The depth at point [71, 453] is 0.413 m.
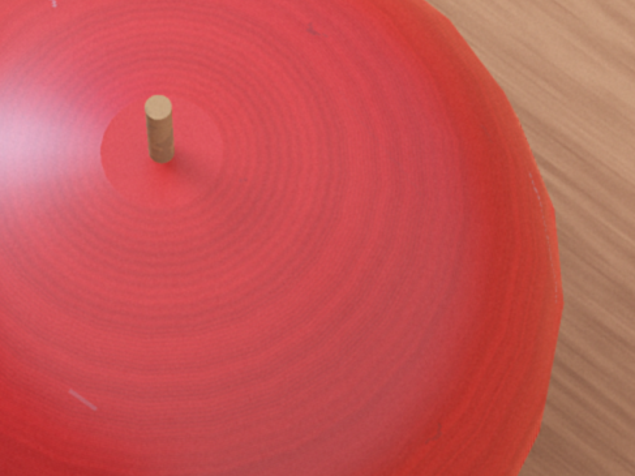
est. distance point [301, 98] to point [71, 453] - 0.051 m
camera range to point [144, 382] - 0.41 m
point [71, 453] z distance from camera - 0.413 m
